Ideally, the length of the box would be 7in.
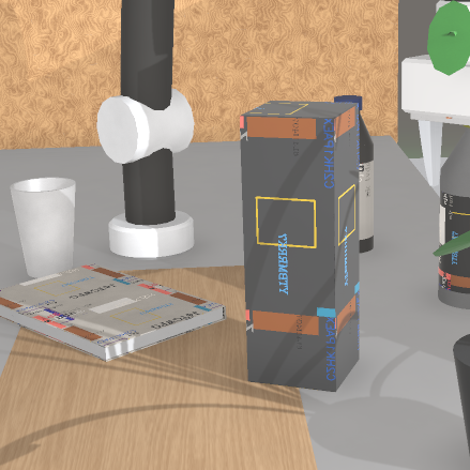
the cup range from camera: 46in.
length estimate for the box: 9in.
